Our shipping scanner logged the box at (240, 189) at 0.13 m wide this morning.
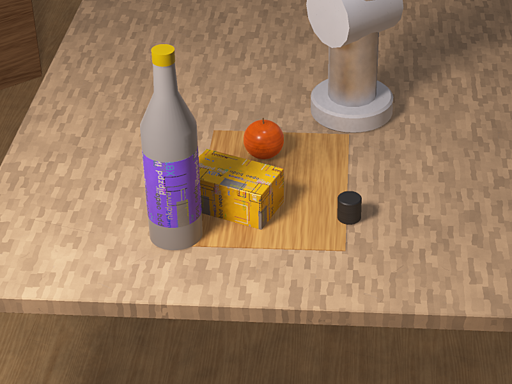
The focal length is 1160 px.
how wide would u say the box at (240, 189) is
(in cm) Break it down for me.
Real size ≈ 13.0 cm (from the question)
No estimate is needed, so the answer is 13.0 cm.
